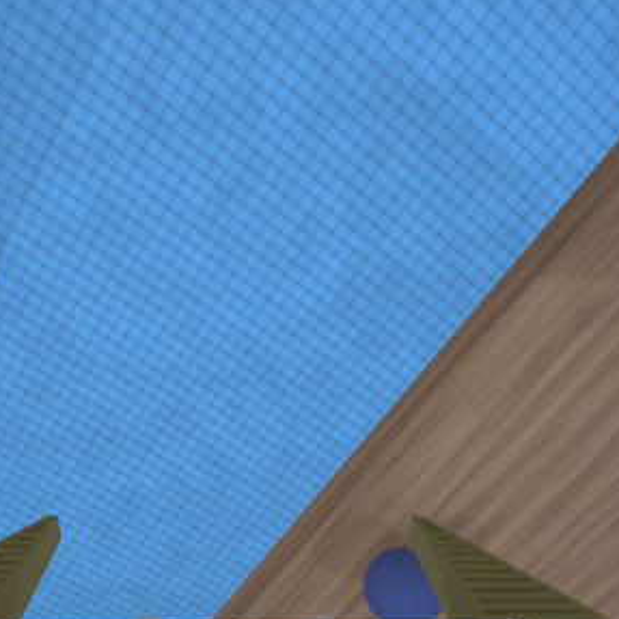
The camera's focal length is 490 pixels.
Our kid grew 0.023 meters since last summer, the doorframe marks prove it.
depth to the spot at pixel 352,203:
0.875 meters
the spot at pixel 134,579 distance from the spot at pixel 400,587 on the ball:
0.938 meters
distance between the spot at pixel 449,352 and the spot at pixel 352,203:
0.65 meters
